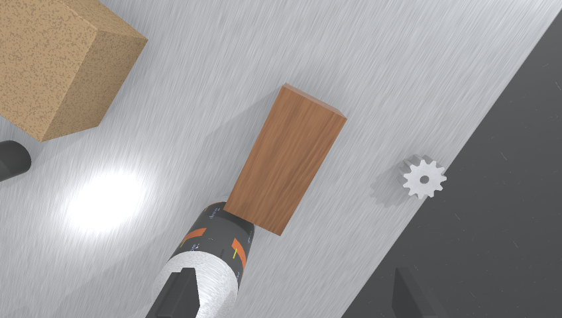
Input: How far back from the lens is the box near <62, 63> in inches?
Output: ~8.5 in
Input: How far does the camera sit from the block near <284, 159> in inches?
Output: ~9.6 in
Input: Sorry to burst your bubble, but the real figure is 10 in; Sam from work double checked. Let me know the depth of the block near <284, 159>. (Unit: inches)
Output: 10 in
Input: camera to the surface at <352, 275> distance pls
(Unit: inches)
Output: ~13.9 in
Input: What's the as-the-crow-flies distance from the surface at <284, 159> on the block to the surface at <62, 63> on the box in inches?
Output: ~7.5 in
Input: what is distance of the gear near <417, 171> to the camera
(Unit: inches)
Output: ~11.4 in
